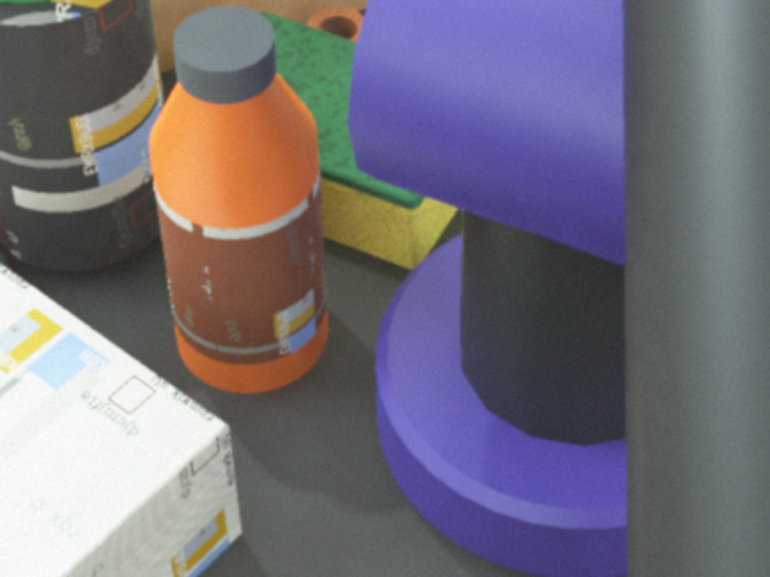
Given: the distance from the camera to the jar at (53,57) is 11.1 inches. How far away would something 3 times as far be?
Going by the figure you gave, it's 33.3 inches.

